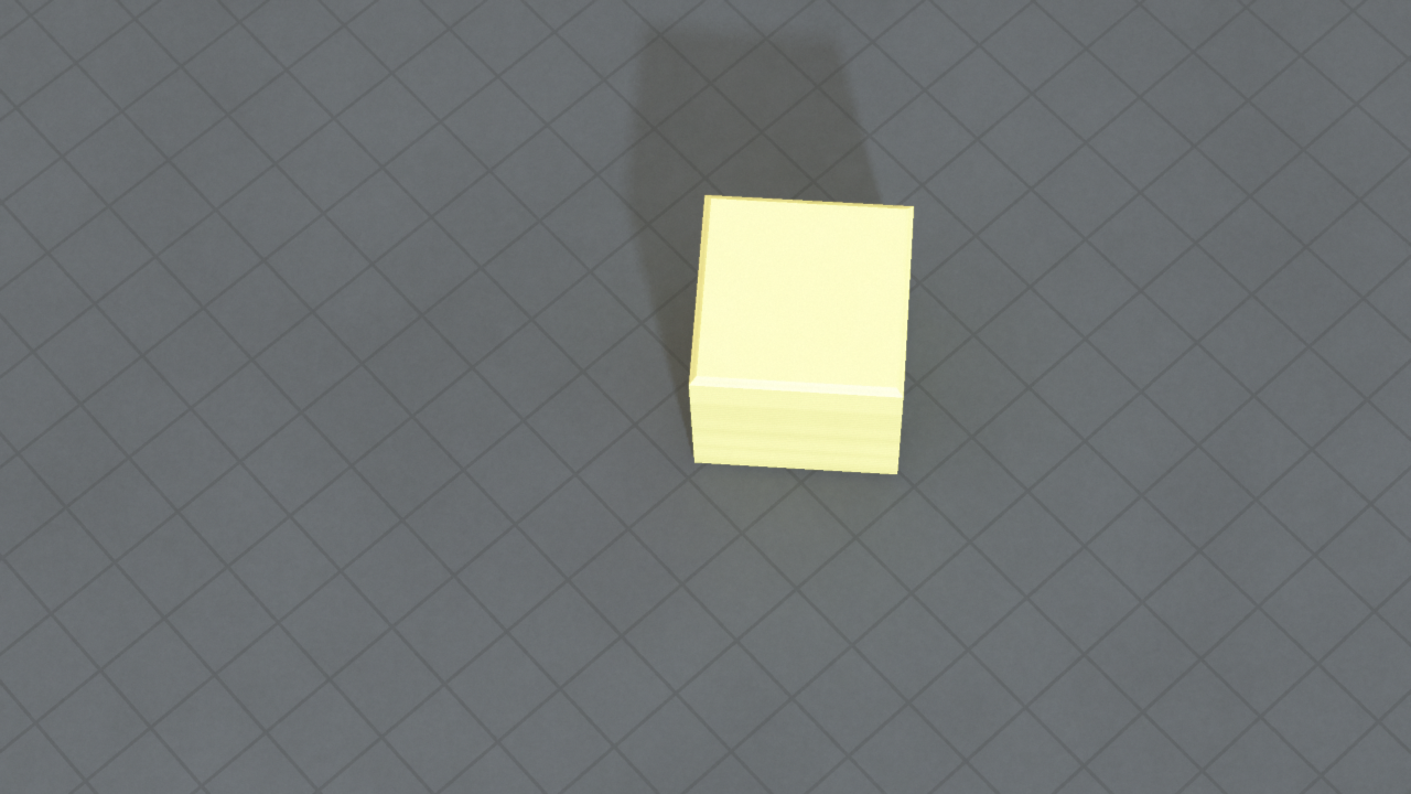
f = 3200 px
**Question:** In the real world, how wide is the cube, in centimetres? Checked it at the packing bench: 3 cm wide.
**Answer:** 3

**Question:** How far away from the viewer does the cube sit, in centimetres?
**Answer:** 45.1

